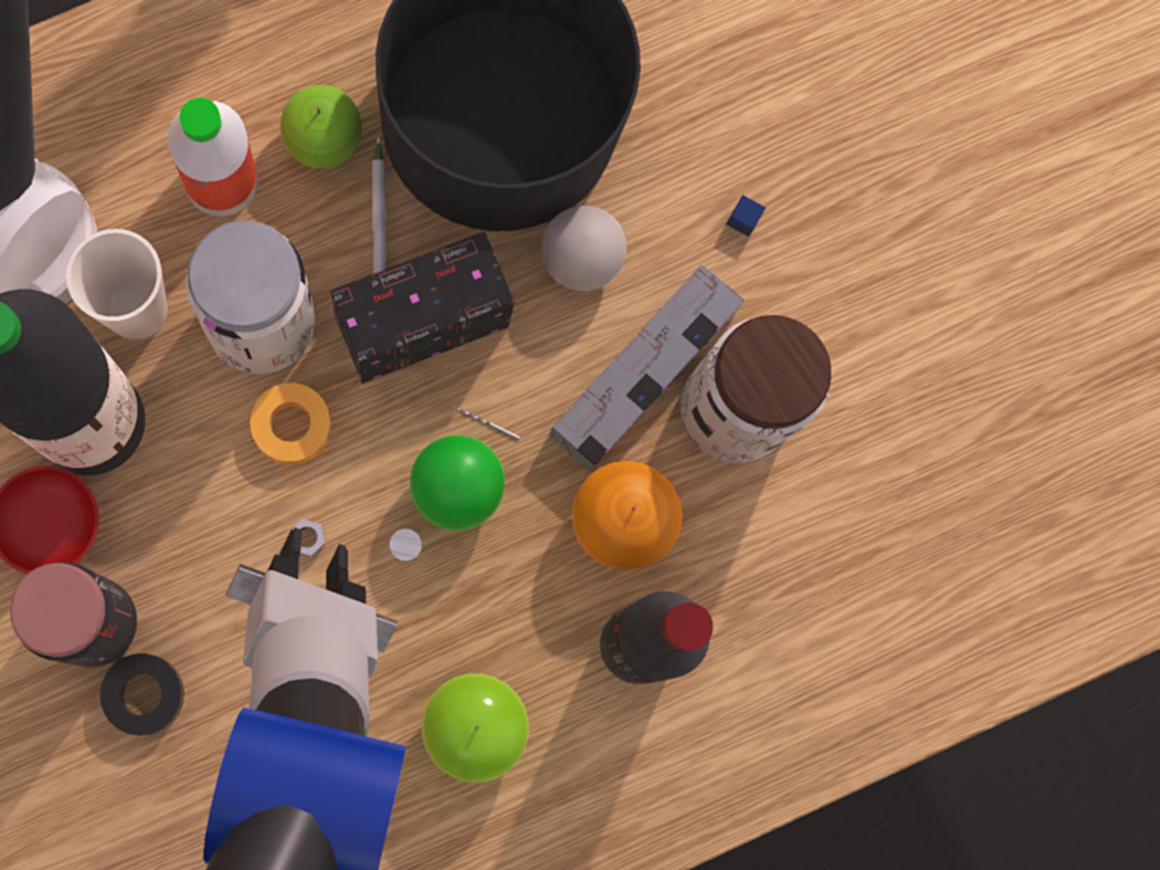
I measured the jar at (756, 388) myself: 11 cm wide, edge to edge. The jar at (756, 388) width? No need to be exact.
11 cm
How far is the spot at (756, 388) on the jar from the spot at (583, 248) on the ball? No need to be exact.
around 24 cm
